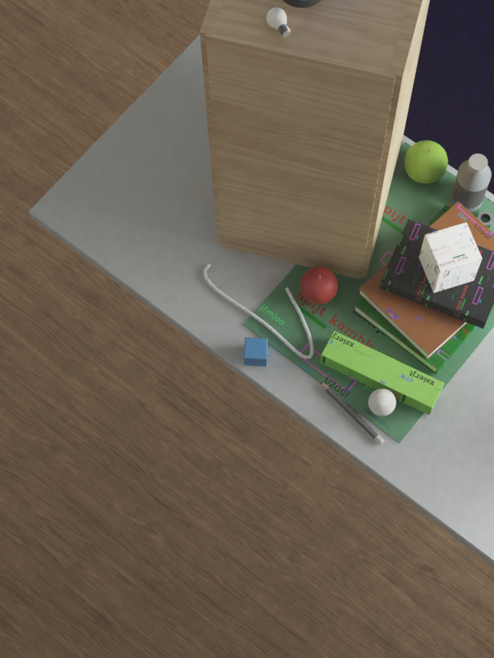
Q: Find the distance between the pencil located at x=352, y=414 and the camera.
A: around 1.95 m
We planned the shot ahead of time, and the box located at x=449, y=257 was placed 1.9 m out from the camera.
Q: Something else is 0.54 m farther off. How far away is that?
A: 2.44 m
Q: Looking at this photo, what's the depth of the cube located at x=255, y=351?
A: around 1.98 m
